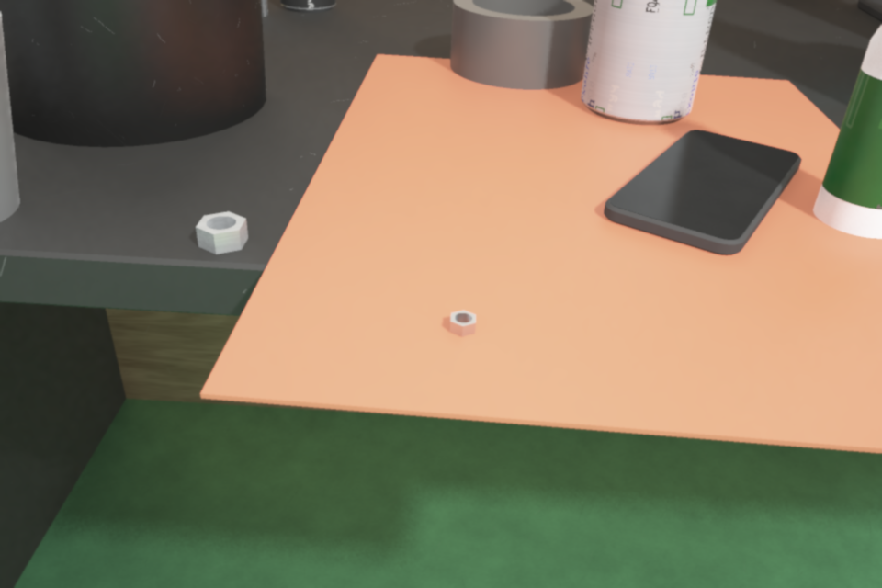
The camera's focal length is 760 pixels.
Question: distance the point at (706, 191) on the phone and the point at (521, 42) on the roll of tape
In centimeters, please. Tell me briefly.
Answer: It comes to 20.1 centimeters.

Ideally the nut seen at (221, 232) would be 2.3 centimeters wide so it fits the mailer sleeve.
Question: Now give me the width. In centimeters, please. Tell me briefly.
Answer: I'd estimate 2.1 centimeters.

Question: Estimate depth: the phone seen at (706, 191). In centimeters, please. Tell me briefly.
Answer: The depth is 39.1 centimeters.

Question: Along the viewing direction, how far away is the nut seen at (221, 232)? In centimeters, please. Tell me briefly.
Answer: Looks like 33.2 centimeters.

